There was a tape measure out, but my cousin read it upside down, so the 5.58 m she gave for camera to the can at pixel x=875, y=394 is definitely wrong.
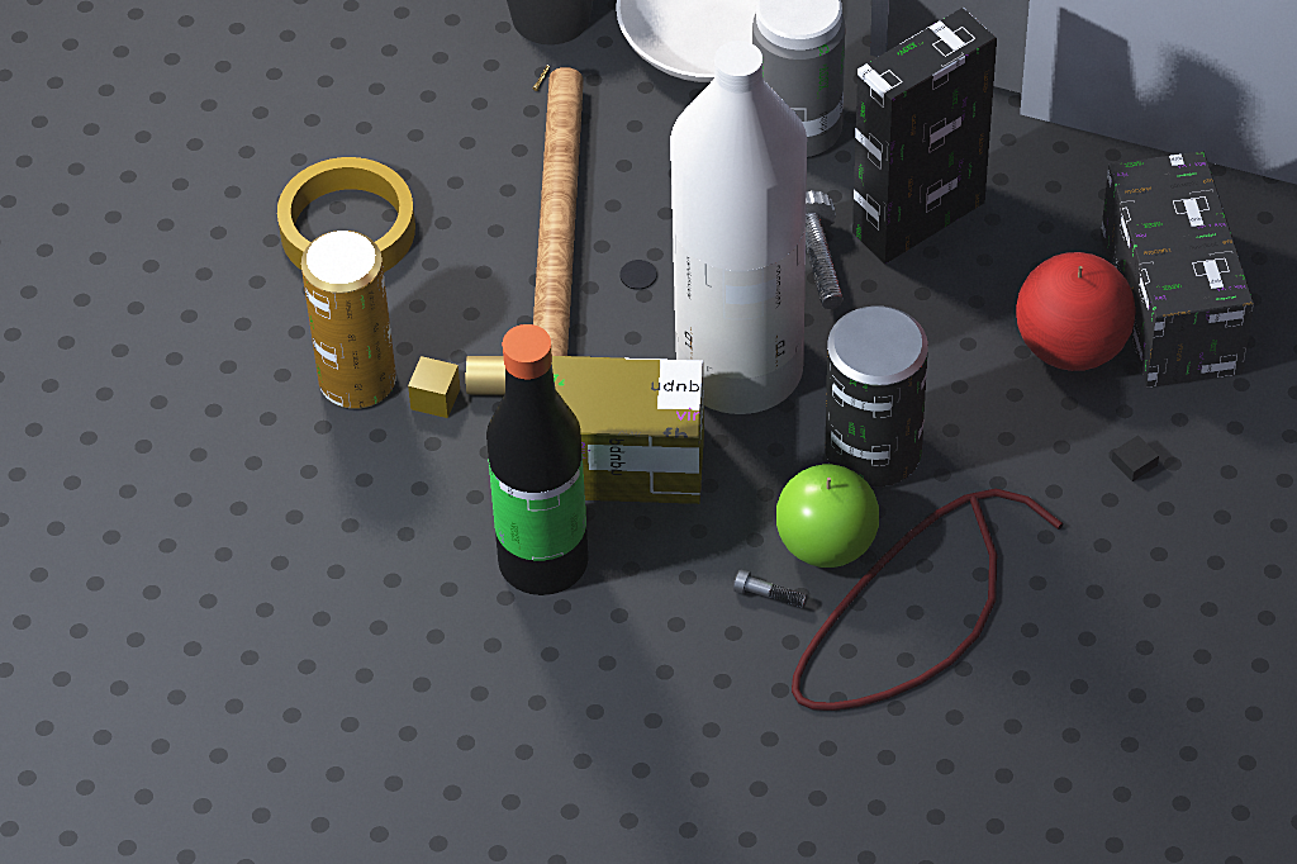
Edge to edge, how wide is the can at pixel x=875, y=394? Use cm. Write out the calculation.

Depth ≈ 255.2 cm
Edge pixels: (826, 395), (923, 397)
Size in the image = √((923 - 826)² + (397 - 395)²) = 97 px
Focal length ≈ 3870 px
Real size = depth · size in the image / focal length = 255.2 · 97 / 3870 = 6.4 cm
